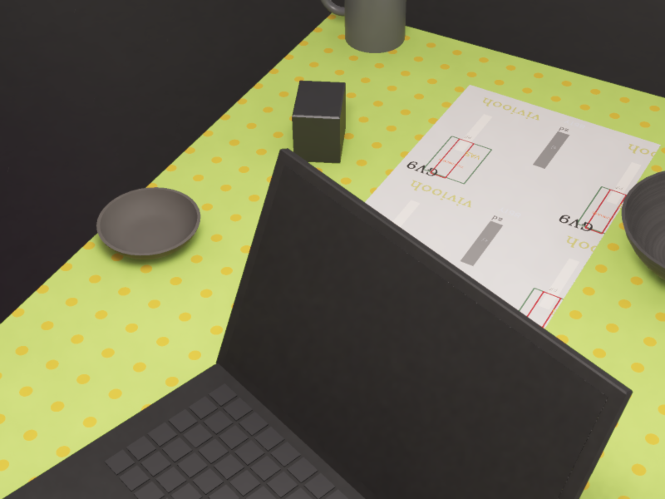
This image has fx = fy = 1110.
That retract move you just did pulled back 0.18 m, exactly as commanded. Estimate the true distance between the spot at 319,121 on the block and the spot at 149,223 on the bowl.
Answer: 0.188 m
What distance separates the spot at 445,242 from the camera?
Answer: 1.004 m
